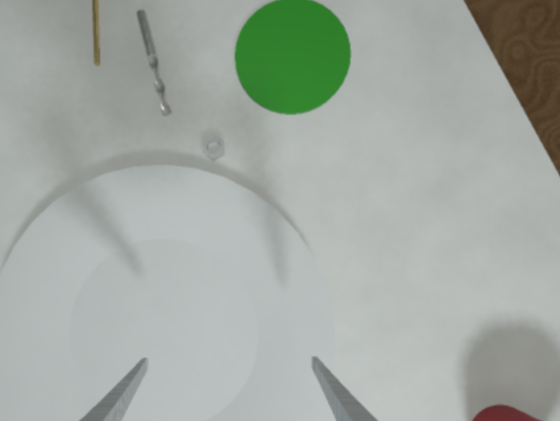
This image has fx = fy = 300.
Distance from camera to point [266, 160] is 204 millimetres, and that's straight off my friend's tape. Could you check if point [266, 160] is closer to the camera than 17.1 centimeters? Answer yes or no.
no

